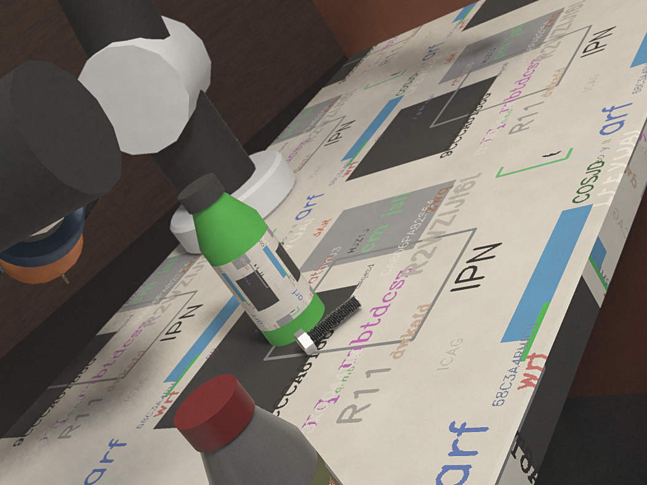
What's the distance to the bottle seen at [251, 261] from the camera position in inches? 23.7 inches.
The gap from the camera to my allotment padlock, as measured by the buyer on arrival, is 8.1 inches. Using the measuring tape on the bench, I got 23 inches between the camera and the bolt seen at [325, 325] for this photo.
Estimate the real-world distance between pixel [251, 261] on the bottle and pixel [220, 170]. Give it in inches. 11.5 inches.
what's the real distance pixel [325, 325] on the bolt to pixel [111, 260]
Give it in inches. 132.7 inches.
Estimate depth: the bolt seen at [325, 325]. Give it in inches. 23 inches.
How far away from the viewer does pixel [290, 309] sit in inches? 23.8 inches.
